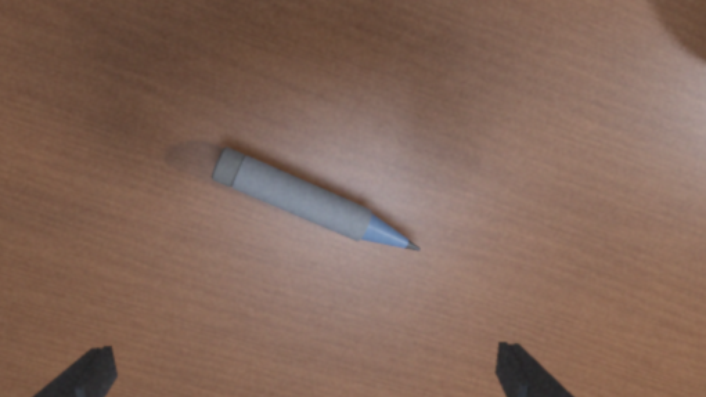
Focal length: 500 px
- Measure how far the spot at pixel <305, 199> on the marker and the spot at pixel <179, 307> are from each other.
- 85mm.
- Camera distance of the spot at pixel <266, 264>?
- 221mm.
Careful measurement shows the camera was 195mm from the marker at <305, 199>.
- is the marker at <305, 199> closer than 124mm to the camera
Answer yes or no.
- No.
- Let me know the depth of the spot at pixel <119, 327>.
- 228mm.
